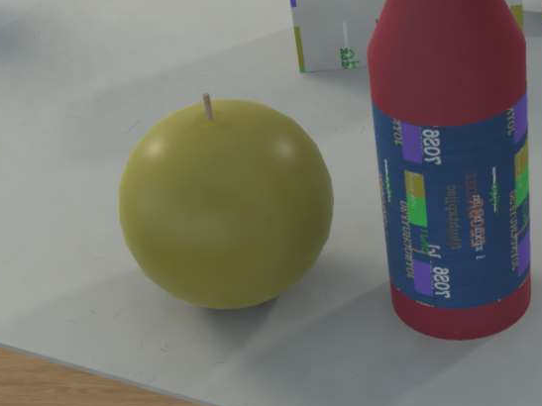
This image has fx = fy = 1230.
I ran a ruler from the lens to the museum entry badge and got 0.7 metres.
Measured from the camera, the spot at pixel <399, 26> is 0.4 metres away.
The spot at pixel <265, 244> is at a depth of 0.44 metres.
